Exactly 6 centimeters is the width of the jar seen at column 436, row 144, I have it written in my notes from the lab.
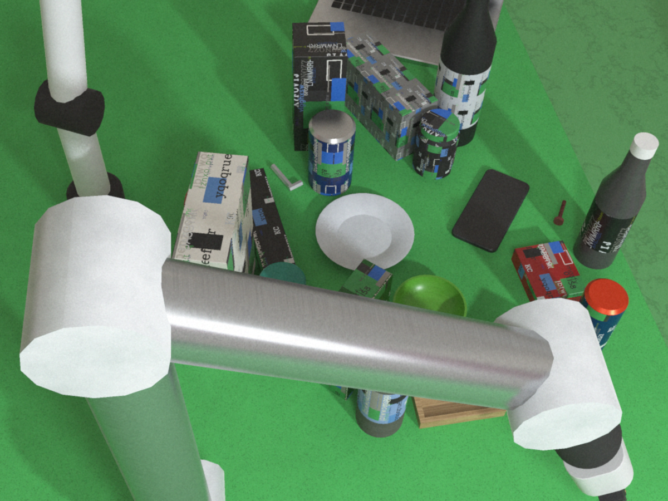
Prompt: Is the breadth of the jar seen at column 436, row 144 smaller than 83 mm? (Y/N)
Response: Y.

